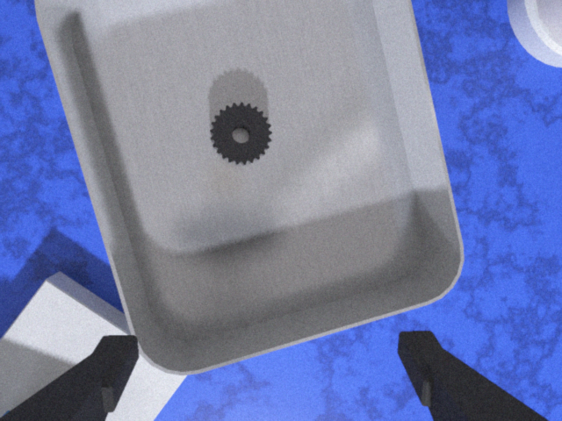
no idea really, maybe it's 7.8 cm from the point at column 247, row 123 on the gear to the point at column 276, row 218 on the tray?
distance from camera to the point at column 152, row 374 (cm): 26.2
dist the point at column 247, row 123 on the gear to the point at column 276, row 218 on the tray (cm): 6.5
